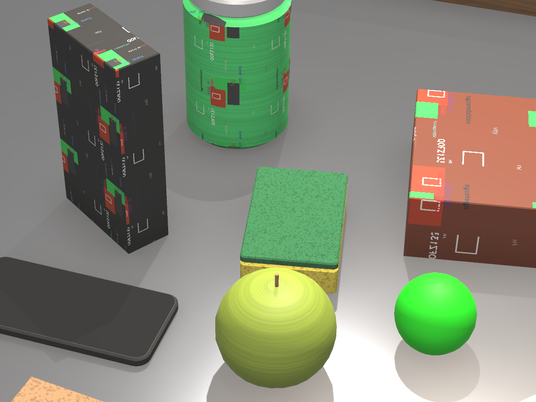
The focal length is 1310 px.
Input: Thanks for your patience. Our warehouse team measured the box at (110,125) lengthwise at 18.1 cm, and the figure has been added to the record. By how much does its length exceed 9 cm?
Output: 9.1 cm
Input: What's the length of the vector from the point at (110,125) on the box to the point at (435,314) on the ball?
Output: about 26.3 cm
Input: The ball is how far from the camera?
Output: about 87.9 cm
